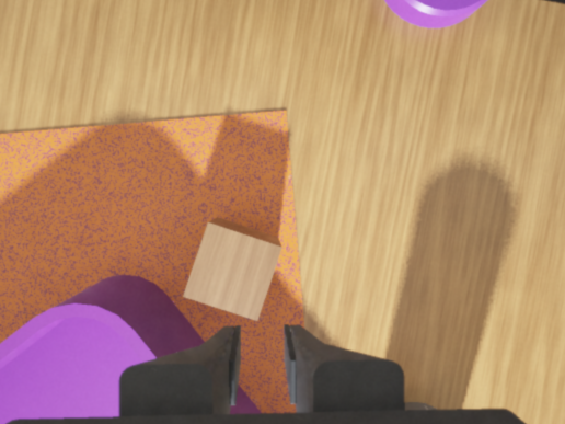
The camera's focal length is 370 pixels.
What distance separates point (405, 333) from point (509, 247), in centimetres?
about 10.5 centimeters
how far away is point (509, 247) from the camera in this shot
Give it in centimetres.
about 29.7 centimeters
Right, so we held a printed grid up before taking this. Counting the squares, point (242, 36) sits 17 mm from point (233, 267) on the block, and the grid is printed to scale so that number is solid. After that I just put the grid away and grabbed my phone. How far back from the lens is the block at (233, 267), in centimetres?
about 23.5 centimeters
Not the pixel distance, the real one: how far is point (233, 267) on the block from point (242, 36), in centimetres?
I think there's been a mix-up: it looks like 17.3 centimeters, not 17 mm.
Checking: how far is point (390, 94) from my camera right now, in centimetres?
about 28.6 centimeters
